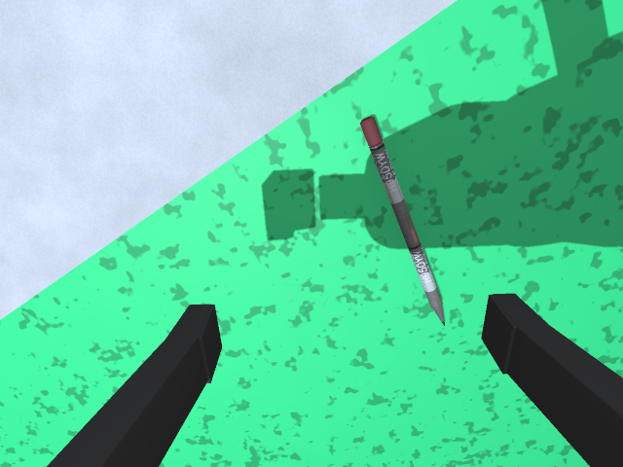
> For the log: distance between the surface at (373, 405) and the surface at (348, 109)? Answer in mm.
191
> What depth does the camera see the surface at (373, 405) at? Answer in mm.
255
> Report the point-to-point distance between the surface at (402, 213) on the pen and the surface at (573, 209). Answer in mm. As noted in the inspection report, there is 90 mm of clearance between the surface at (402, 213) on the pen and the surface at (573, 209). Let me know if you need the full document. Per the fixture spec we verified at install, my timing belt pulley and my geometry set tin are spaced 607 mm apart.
90
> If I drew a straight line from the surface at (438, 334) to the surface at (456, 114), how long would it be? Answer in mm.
128
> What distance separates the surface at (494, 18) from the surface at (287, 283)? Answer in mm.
159
